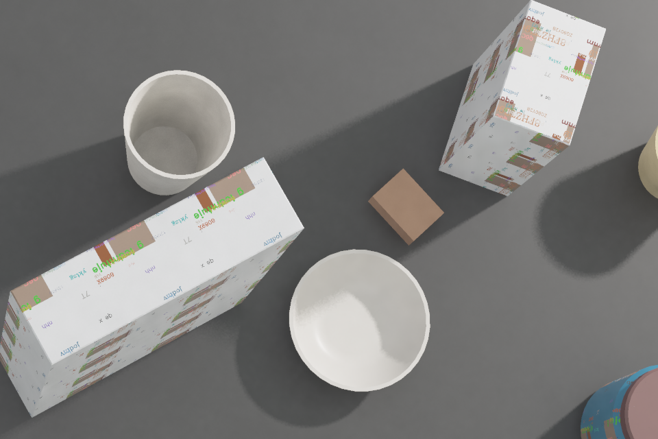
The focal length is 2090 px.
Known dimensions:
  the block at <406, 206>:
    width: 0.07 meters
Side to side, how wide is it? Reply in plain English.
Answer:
0.07 meters
